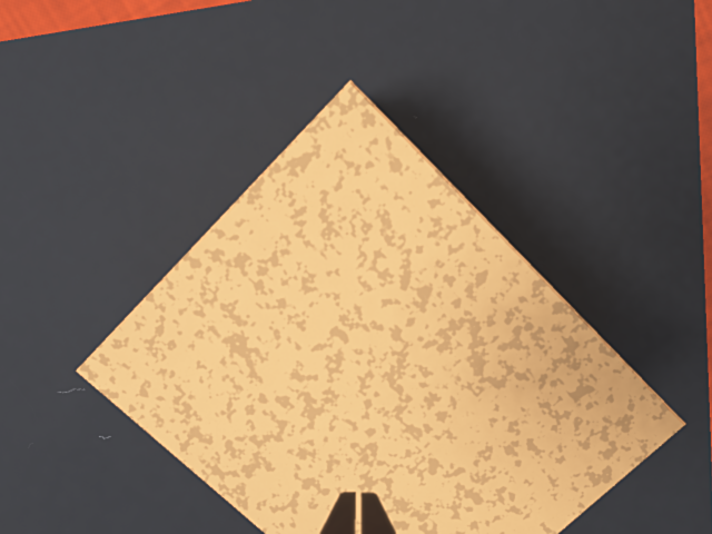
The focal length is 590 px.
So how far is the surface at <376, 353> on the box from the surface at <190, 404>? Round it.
0.05 m
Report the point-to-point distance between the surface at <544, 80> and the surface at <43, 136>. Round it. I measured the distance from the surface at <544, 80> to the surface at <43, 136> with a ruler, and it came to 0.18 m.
0.18 m
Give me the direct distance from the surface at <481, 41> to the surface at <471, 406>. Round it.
0.13 m
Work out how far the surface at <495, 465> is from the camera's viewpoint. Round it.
0.17 m
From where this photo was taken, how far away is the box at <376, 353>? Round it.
0.16 m
